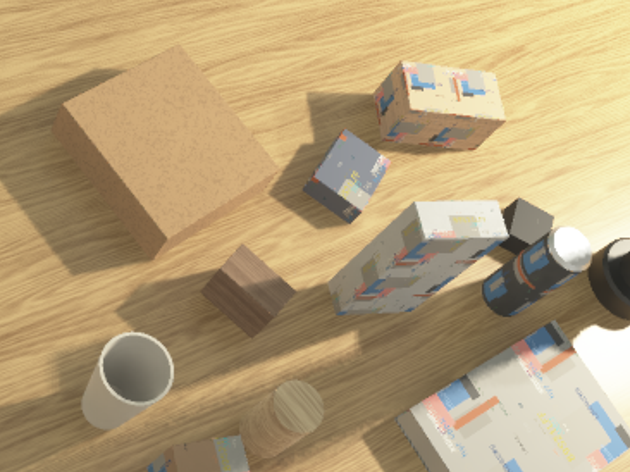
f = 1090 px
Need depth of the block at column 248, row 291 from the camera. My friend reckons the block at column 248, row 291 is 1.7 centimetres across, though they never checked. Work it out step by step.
Real size ≈ 7.1 cm
Edge pixels: (220, 267), (274, 315)
Size in pixels = √((274 − 220)² + (315 − 267)²) = 72 px
Depth = focal length × real size ÷ size in pixels = 1090 × 7.1 ÷ 72 = 107.5 cm
